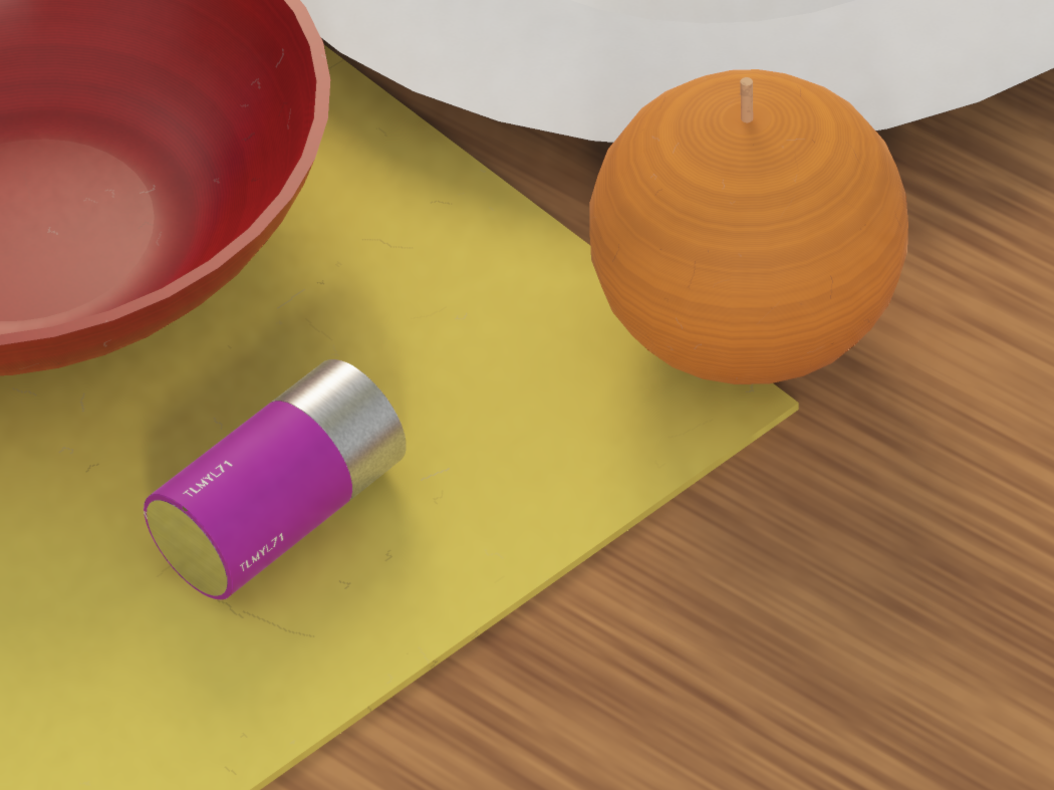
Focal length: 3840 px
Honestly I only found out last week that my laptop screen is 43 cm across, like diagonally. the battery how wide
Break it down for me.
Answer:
Distance from the camera ≈ 77.8 cm
Opposite edges: (236, 428), (315, 527)
Apparent span = √((315 - 236)² + (527 - 428)²) = 127 px
Actual span = distance from the camera × apparent span / focal length = 77.8 × 127 / 3840 = 2.6 cm
